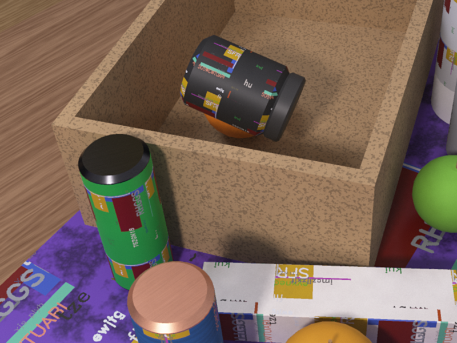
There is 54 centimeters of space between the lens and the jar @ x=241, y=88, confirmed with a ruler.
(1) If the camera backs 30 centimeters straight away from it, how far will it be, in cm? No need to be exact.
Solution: 84 centimeters.
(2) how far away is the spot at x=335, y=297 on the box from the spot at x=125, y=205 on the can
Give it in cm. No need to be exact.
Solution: 15 centimeters.
